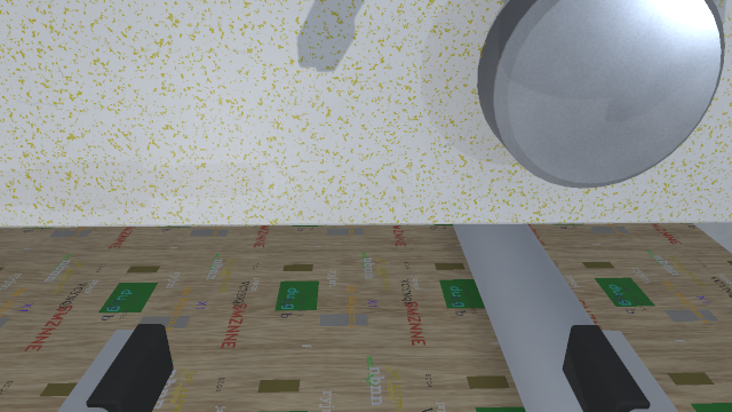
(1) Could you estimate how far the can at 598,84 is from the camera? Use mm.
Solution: 180 millimetres
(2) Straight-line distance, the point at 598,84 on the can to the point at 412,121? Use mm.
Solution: 76 millimetres
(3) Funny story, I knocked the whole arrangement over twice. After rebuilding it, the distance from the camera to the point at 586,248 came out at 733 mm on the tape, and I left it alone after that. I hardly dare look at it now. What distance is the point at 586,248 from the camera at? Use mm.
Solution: 733 millimetres
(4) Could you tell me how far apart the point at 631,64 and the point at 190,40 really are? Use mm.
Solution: 170 millimetres
